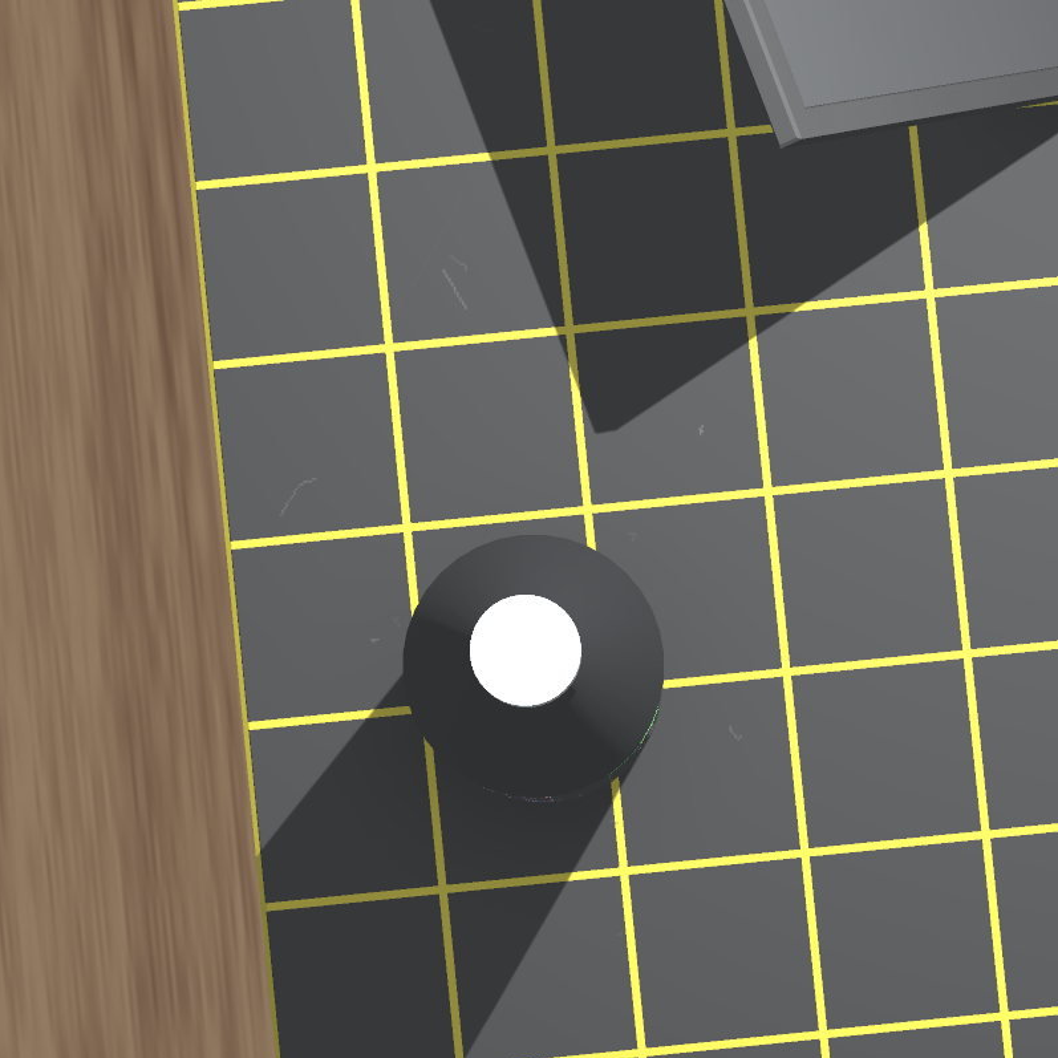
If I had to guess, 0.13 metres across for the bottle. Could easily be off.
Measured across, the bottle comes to 0.08 metres.
